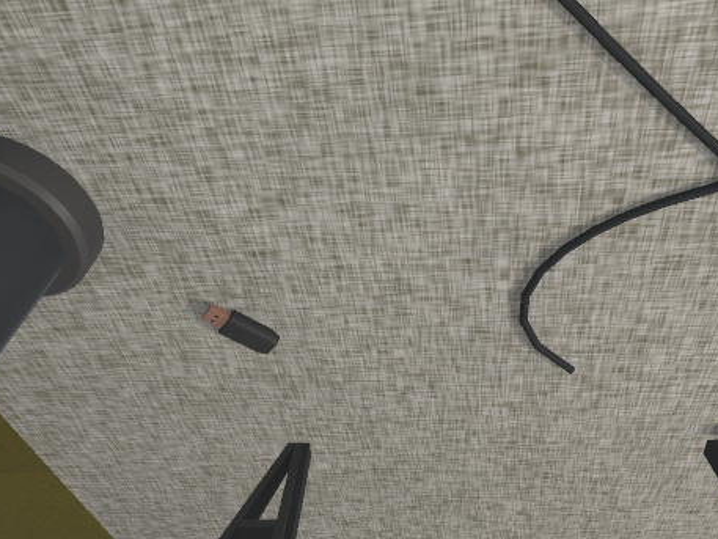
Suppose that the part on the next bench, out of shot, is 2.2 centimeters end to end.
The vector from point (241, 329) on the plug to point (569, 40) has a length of 23 centimeters.
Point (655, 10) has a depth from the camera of 21 centimeters.
